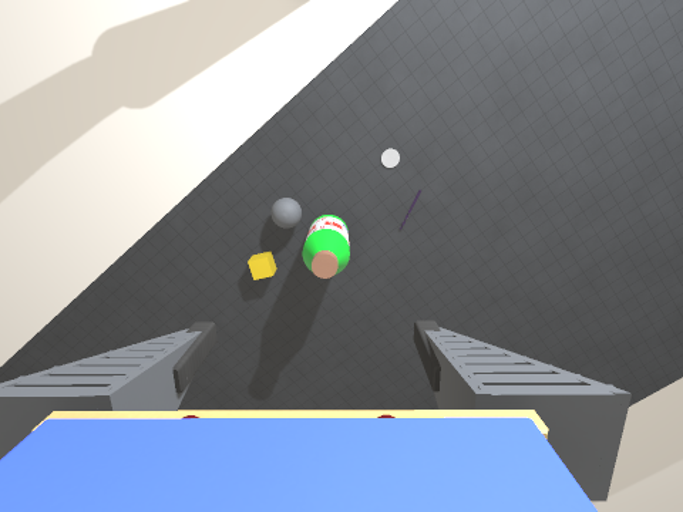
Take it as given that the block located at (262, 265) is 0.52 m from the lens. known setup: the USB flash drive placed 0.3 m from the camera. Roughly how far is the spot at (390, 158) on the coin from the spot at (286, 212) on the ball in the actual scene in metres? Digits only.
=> 0.16
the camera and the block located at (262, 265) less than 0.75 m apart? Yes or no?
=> yes
